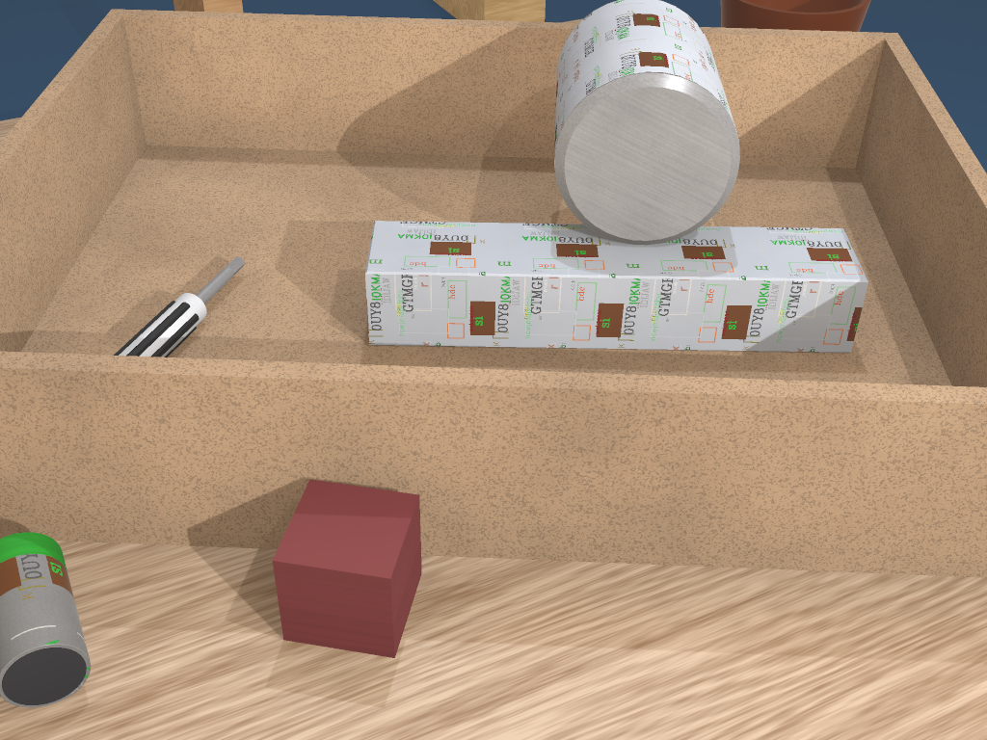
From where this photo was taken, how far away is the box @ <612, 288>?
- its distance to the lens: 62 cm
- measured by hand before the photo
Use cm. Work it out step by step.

Distance from the camera = 62.0 cm (from the question)
Answer: 62.0 cm
